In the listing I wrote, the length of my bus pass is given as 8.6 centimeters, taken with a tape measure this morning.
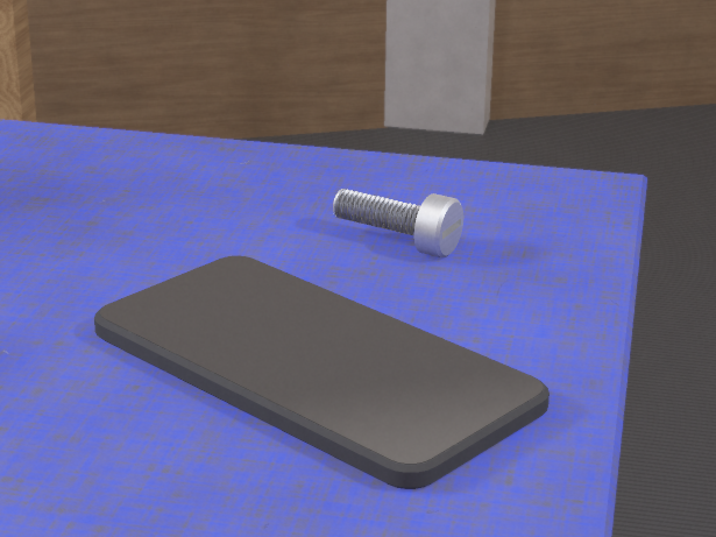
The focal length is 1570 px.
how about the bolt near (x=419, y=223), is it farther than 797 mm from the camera no
